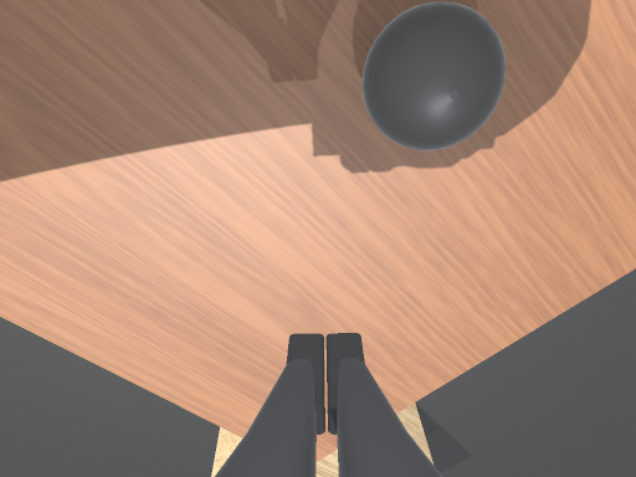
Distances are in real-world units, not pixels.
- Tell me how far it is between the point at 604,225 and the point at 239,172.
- About 0.22 metres
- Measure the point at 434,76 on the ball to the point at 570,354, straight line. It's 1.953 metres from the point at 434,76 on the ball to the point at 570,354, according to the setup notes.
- 1.953 metres
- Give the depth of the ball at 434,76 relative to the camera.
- About 0.137 metres
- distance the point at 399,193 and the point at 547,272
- About 0.119 metres
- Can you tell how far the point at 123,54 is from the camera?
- About 0.177 metres
